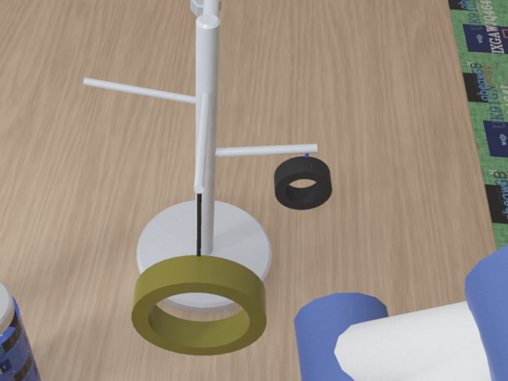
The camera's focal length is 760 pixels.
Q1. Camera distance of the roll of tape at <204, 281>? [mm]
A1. 531

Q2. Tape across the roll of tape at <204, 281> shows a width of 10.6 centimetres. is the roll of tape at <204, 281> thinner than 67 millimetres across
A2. Nope.

